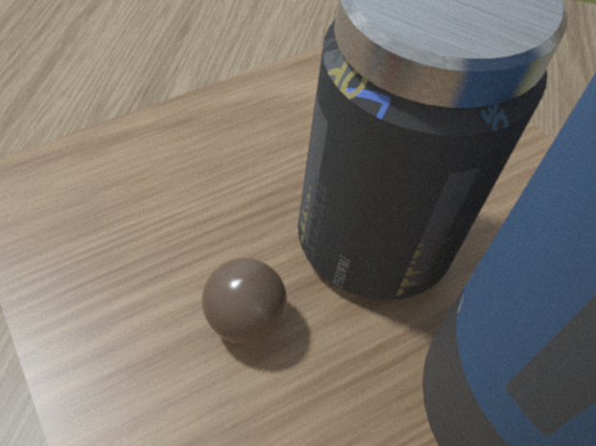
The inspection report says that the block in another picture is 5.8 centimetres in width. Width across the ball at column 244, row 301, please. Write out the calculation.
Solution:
Distance ≈ 20.1 cm
Edge pixels: (202, 300), (286, 300)
Span in pixels = 286 - 202 = 84 px
Focal length ≈ 600 px
True span = distance * span in pixels / focal length = 20.1 * 84 / 600 = 2.8 cm
